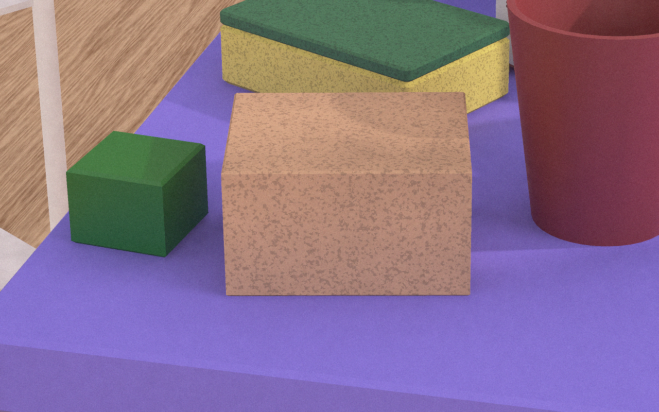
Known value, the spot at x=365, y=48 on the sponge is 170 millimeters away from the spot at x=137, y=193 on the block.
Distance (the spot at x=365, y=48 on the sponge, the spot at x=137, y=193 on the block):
170 millimeters
